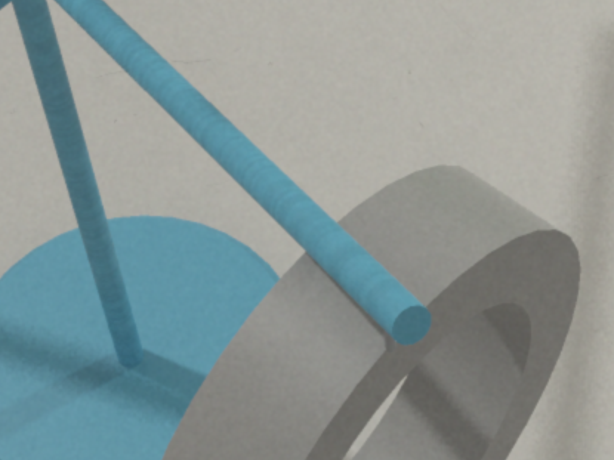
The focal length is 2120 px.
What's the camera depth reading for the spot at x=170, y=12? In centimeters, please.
About 77.2 centimetres
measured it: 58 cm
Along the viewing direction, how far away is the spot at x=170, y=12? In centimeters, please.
58 centimetres
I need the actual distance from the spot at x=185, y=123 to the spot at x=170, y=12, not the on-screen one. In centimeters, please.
About 27.1 centimetres
